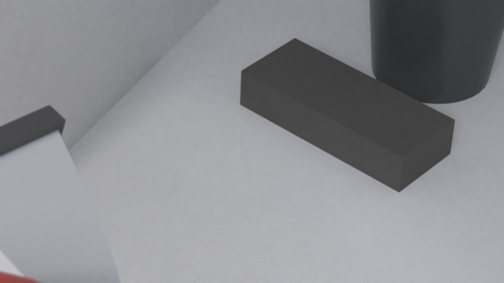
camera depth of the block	0.688 metres
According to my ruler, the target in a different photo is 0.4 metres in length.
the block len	0.098 metres
